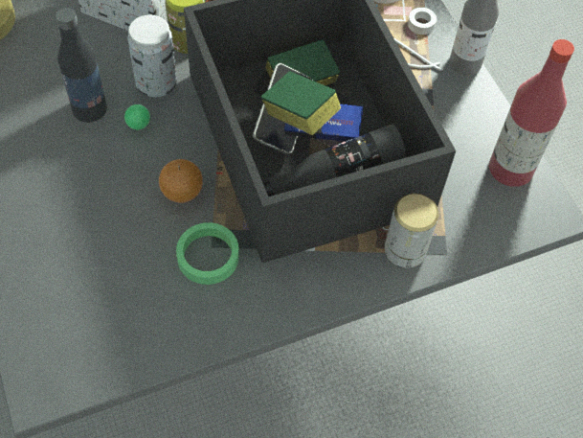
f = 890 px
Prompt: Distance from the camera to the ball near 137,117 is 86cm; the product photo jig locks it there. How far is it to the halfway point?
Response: 43cm

